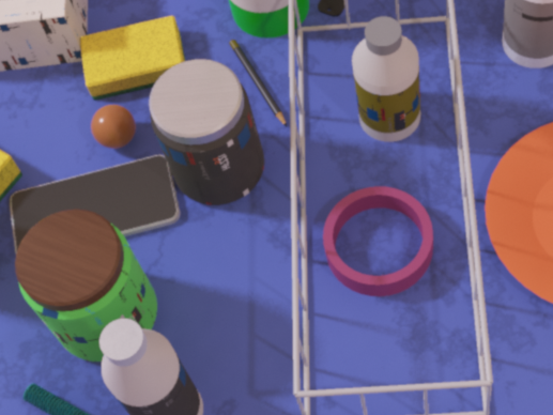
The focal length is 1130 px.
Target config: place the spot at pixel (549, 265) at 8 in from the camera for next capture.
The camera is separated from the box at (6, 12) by 41 in.
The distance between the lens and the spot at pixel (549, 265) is 37 in.
